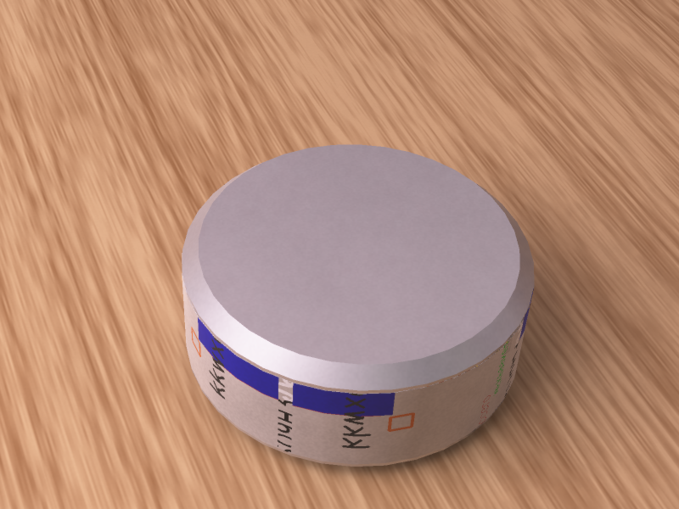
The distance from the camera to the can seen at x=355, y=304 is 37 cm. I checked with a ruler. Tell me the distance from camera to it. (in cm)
I'll go with the given 37 cm.
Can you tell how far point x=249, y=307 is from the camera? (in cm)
The camera is 36.7 cm from point x=249, y=307.
